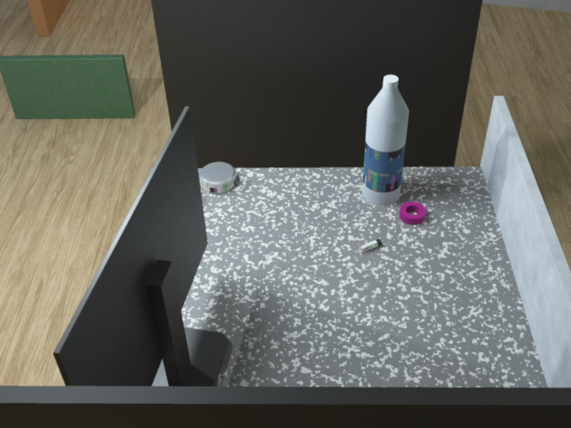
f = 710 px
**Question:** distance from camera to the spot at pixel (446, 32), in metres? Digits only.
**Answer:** 1.873

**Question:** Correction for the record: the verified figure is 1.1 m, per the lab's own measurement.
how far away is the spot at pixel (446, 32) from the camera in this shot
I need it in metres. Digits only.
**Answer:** 1.1

